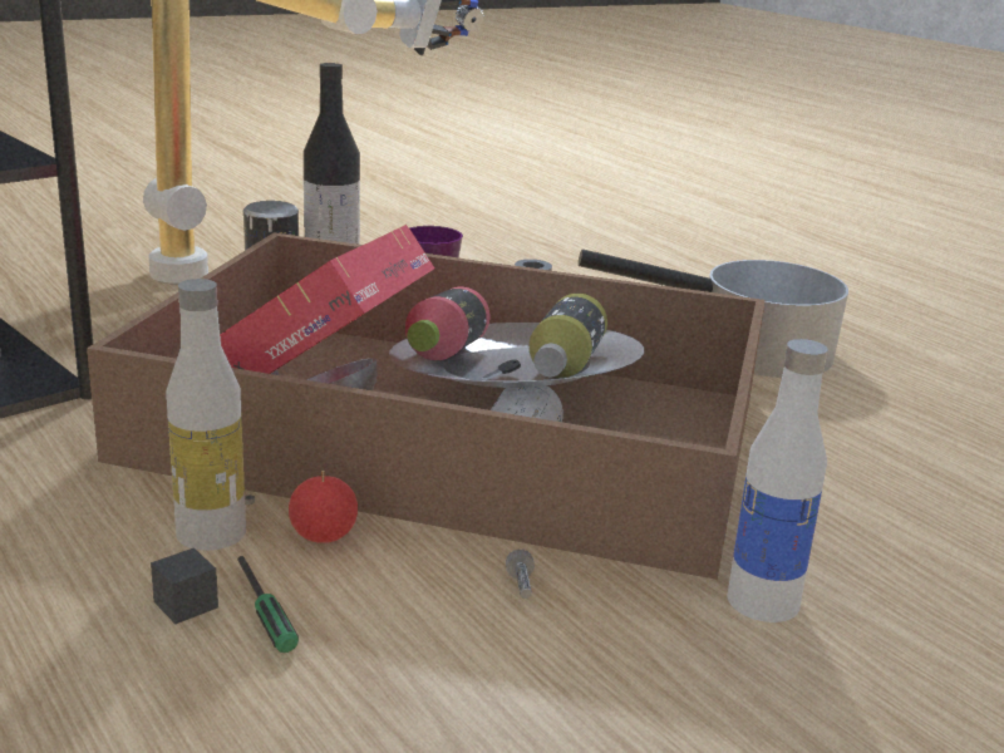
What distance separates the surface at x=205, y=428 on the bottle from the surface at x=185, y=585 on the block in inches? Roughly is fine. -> 5
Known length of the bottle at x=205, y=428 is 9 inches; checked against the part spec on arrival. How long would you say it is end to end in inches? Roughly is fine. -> 9
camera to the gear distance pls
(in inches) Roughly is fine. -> 70
